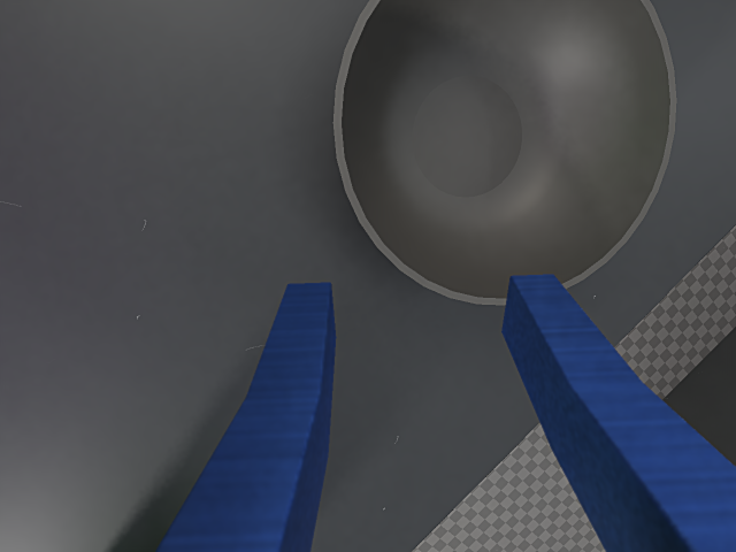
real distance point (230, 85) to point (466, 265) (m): 0.134
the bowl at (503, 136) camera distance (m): 0.229
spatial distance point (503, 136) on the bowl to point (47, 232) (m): 0.216
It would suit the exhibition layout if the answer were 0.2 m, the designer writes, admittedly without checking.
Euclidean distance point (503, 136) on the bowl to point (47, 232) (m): 0.216
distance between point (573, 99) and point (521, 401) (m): 0.165
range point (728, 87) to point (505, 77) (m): 0.134
